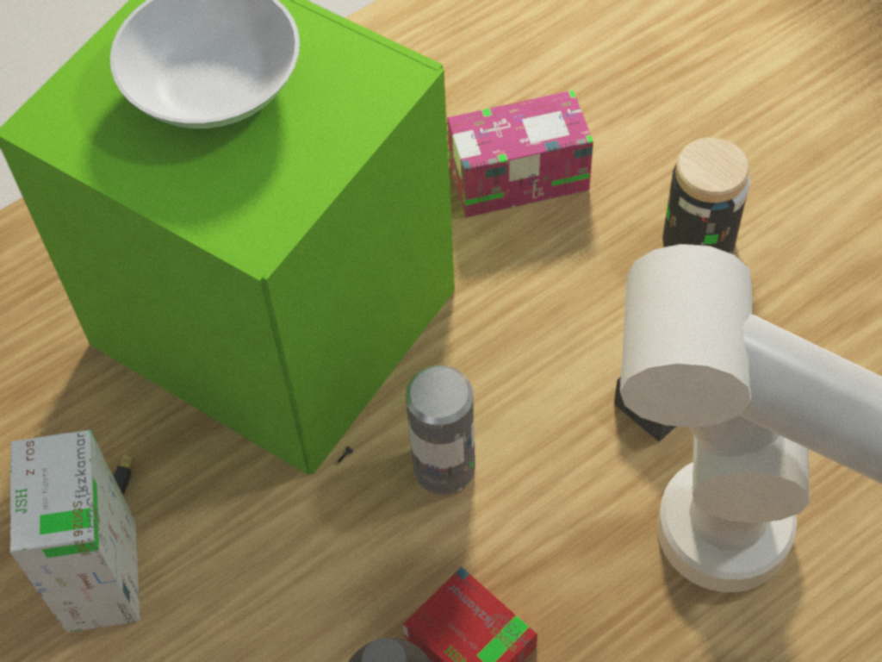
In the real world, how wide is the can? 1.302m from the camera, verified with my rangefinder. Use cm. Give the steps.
Depth ≈ 130.2 cm, as given
Endpoints: (409, 431), (474, 429)
Apparent size = √((474 - 409)² + (431 - 429)²) = 65 px
Focal length ≈ 1490 px
Real size = depth × apparent size / focal length = 130.2 × 65 / 1490 = 5.7 cm
